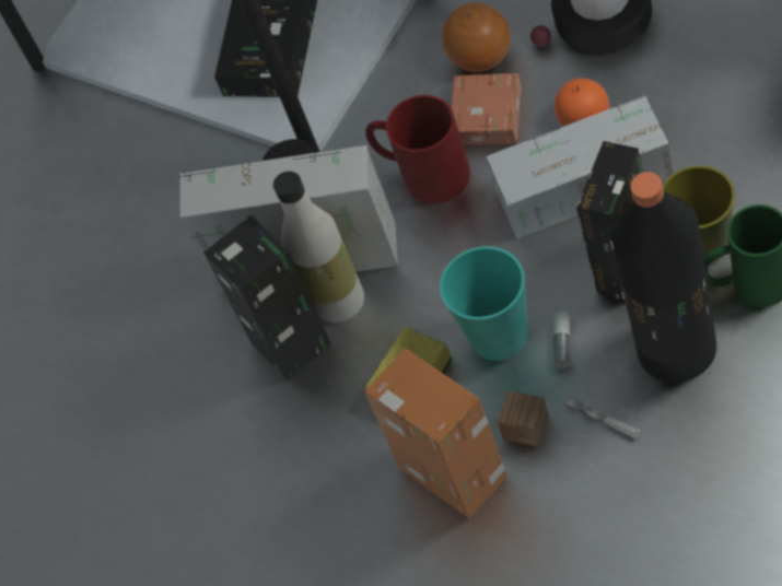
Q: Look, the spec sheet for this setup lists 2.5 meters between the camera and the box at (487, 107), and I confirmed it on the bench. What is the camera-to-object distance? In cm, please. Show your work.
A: Depth ≈ 250.0 cm, as given
So the depth is 250.0 cm.
